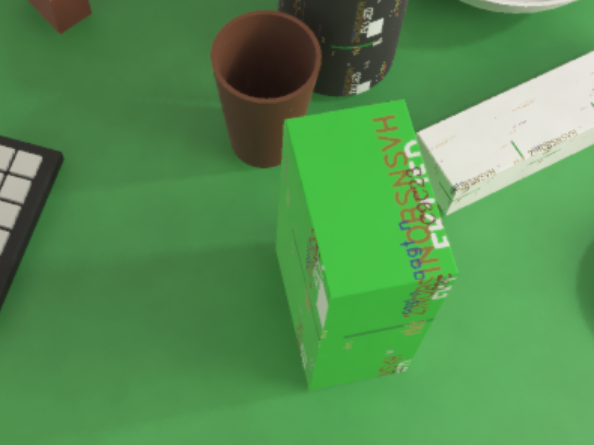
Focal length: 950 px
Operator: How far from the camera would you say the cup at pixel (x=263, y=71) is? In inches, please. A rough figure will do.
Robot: Around 25 inches.
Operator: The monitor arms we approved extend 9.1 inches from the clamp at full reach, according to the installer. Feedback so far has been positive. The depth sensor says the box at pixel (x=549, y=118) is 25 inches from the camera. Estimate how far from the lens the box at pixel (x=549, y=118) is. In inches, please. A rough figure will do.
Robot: That's 25 inches.
